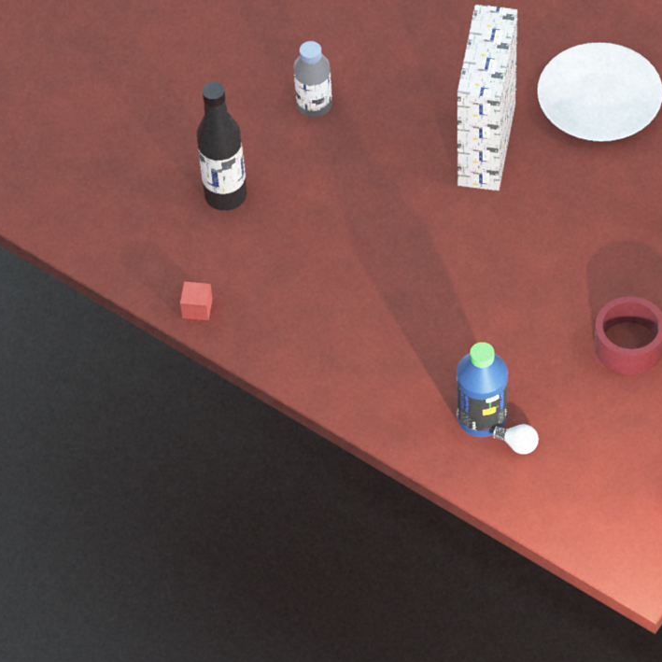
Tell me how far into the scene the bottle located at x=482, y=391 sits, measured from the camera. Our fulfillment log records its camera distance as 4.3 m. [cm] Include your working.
Depth = 430.0 cm (as stated)
Answer: 430.0 cm
